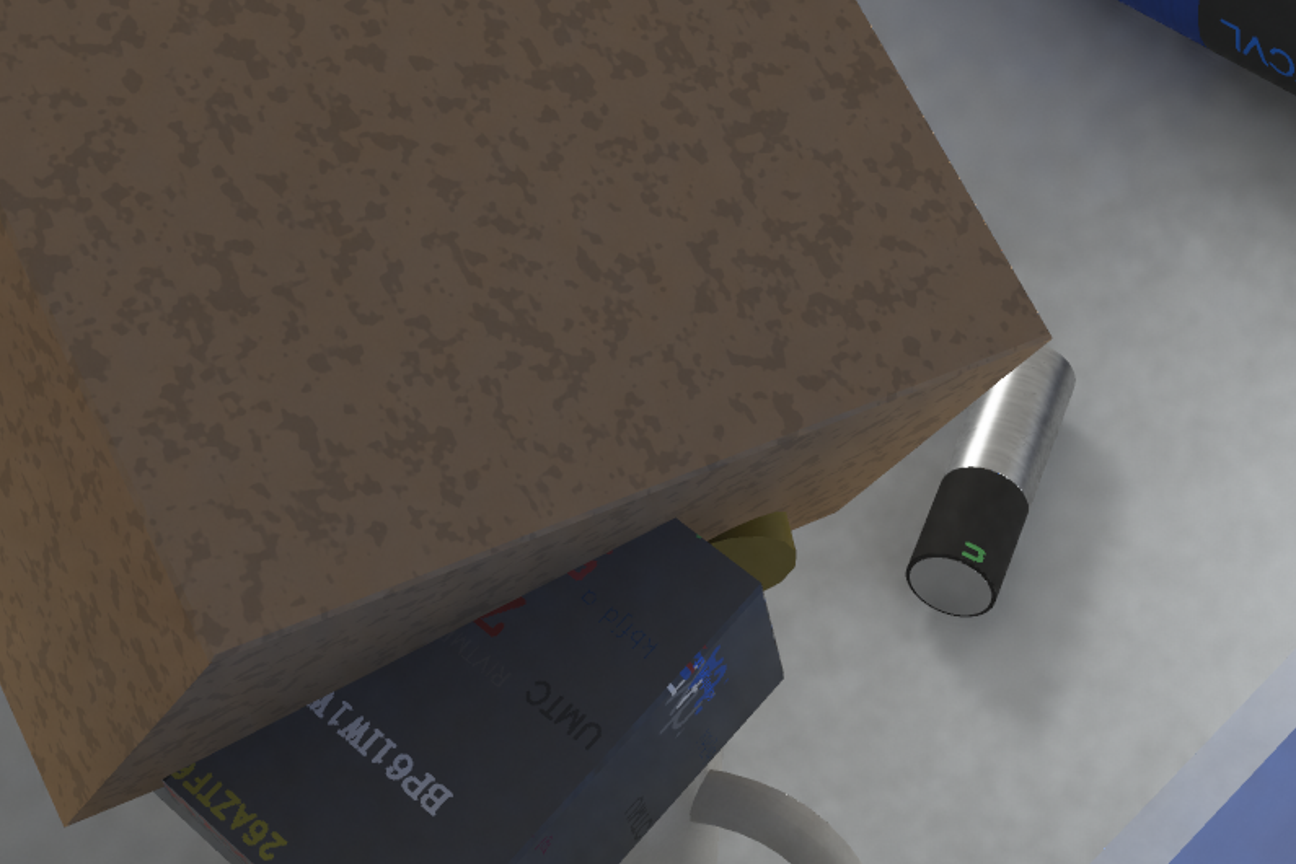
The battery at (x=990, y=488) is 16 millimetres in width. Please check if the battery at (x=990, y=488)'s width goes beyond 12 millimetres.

Yes

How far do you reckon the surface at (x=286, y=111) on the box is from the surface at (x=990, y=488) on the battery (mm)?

Around 212 millimetres

